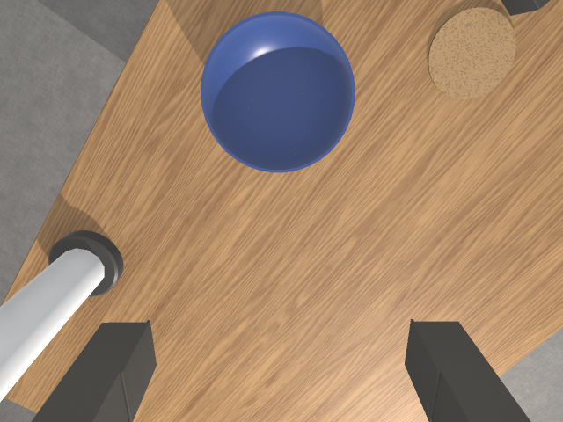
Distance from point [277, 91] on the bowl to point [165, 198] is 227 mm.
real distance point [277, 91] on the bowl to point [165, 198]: 227 mm.
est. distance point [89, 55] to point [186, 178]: 1186 mm.
